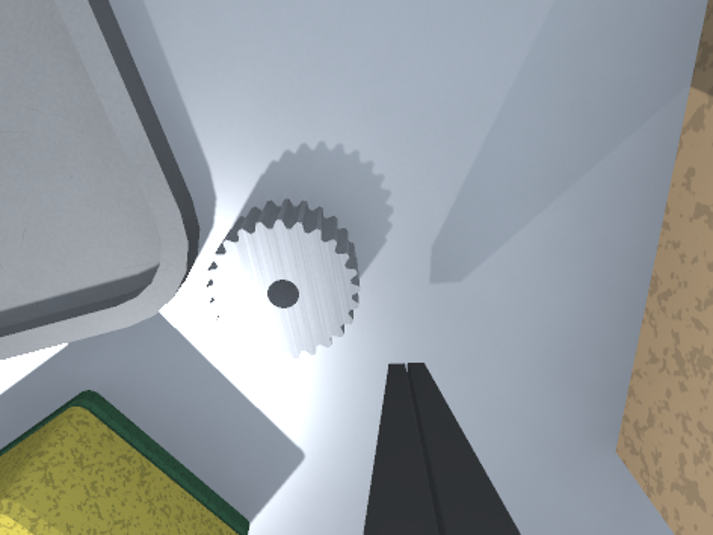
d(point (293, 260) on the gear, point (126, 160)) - 4.4 centimeters
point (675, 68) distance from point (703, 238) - 3.9 centimeters
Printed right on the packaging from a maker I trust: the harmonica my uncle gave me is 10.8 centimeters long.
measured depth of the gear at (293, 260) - 10.6 centimeters
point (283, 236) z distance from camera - 10.3 centimeters
